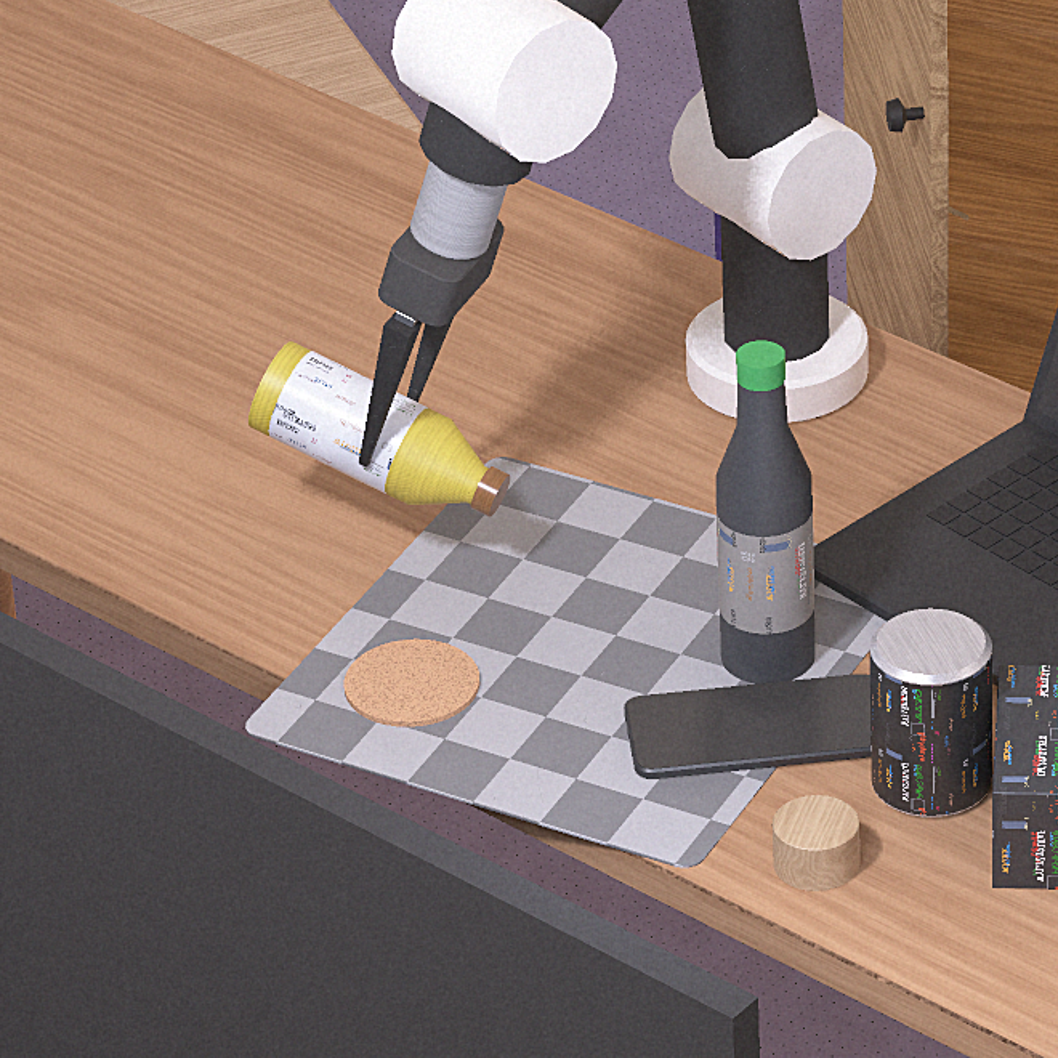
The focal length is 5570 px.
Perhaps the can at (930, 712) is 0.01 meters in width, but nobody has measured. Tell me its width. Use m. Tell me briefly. About 0.07 meters across.
